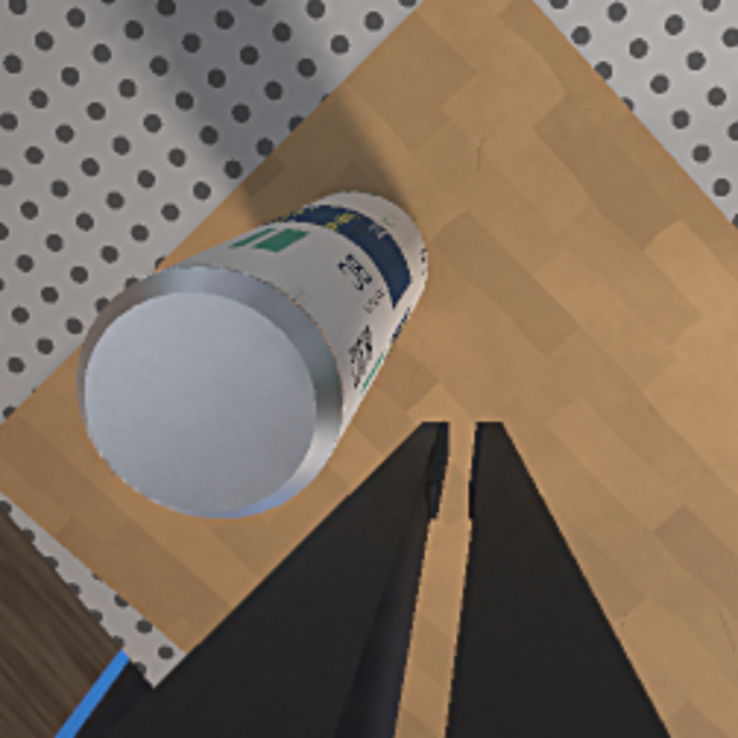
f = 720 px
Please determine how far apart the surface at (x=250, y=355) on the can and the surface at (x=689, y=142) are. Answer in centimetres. 17.8 cm
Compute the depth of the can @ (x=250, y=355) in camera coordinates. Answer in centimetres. 14.5 cm
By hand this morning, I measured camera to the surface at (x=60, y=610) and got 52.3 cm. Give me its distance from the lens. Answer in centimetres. 52.3 cm
